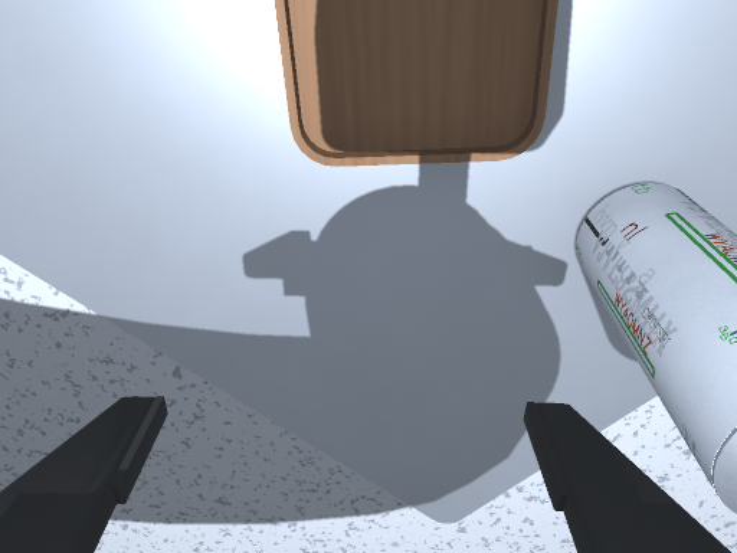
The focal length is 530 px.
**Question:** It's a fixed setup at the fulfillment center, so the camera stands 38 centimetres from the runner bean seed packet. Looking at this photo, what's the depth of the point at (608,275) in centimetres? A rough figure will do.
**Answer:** 21 centimetres or so.

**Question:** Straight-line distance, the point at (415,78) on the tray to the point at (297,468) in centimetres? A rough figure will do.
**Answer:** About 25 centimetres apart.

